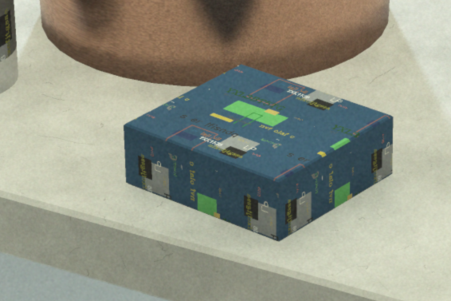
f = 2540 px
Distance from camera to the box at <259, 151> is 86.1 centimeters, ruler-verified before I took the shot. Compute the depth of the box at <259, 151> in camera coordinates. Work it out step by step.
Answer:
Distance ~ 86.1 cm (your figure)
Answer: 86.1 cm
